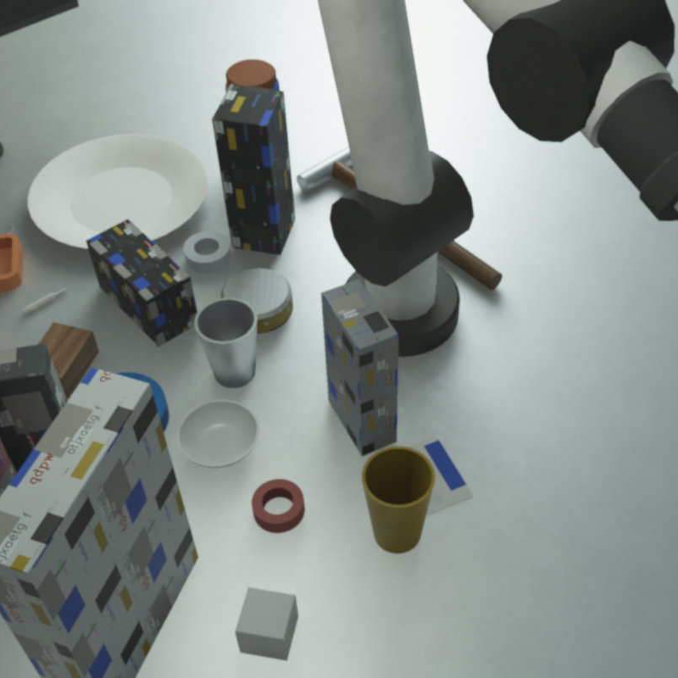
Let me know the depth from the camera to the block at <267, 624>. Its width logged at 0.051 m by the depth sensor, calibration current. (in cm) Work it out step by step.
Real span = 5.1 cm (as stated)
Edge pixels: (239, 618), (294, 628)
Span in pixels = √((294 - 239)² + (628 - 618)²) = 56 px
Focal length ≈ 1000 px
Depth = focal length · real span / span in pixels = 1000 · 5.1 / 56 = 91.1 cm
